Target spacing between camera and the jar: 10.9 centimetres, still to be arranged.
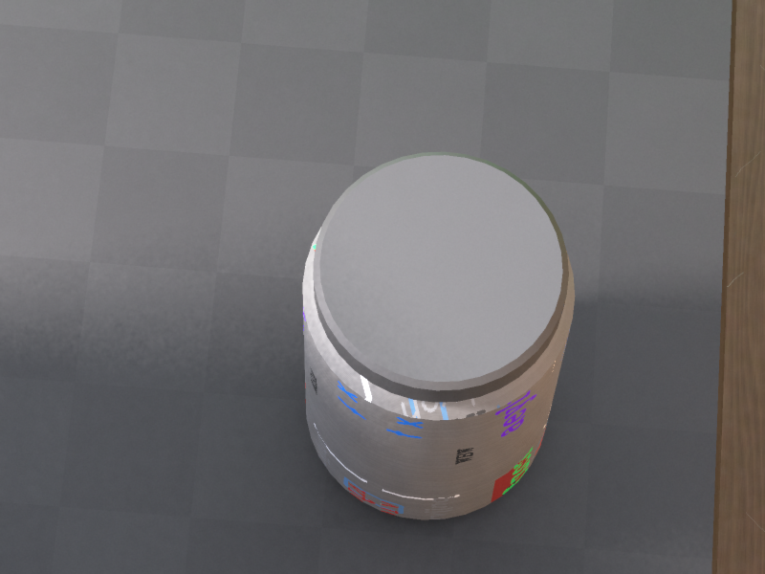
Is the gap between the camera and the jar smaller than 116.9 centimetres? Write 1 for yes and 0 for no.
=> 1
